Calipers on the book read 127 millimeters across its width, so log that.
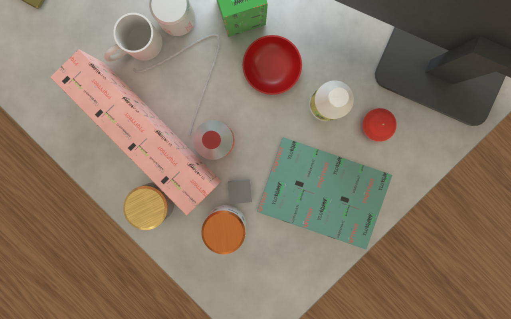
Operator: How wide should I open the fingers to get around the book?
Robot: 127 millimeters
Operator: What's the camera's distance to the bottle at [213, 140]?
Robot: 971 millimeters from the camera.
